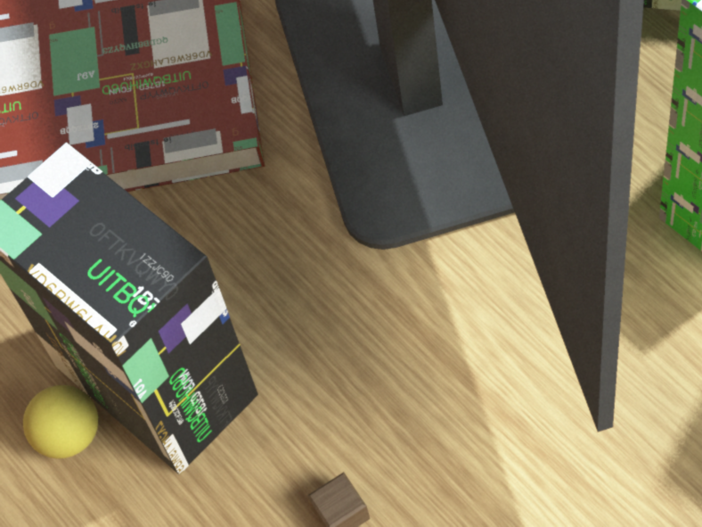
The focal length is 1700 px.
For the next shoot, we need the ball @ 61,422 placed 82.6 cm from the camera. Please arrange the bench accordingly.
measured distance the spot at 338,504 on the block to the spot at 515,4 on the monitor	33.1 cm
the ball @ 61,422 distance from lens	91.3 cm
